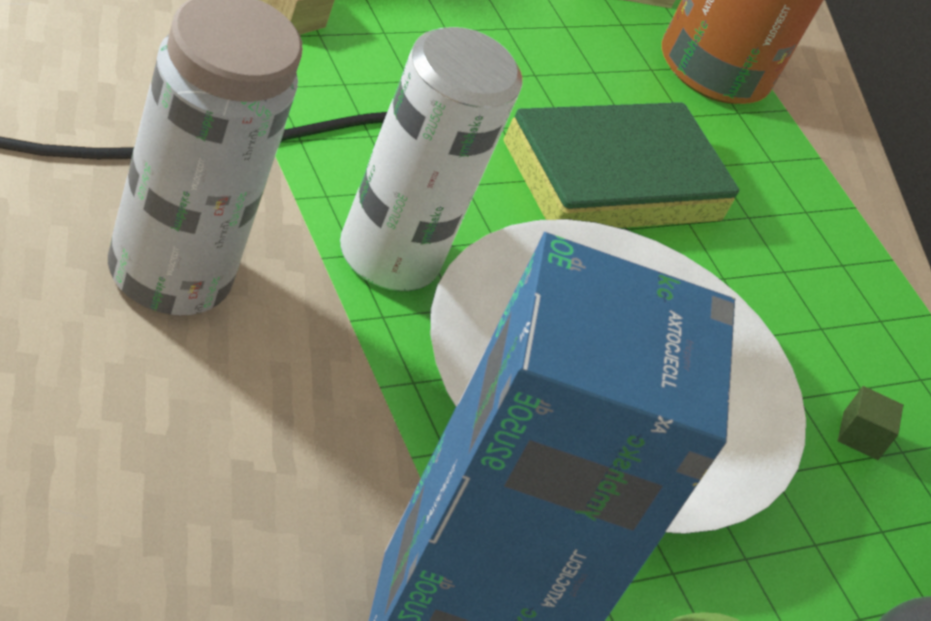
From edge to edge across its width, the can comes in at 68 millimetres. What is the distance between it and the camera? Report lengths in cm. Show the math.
True size ≈ 6.8 cm (as stated)
Edge pixels: (378, 138), (479, 179)
Size in pixels = √((479 - 378)² + (179 - 138)²) = 109 px
Focal length ≈ 1760 px
Depth = focal length × true size / size in pixels = 1760 × 6.8 / 109 = 109.8 cm
